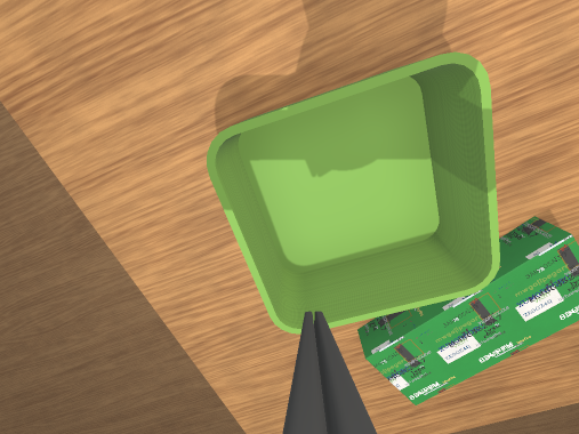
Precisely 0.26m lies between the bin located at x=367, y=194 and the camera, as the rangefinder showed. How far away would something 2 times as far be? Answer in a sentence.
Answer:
That comes to 0.52m.
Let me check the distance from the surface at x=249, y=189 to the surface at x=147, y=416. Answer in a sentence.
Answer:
It comes to 2.148m.
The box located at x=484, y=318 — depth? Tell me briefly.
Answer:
0.263m from the camera.
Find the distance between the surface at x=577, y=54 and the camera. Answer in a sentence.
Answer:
It's 0.22m away.
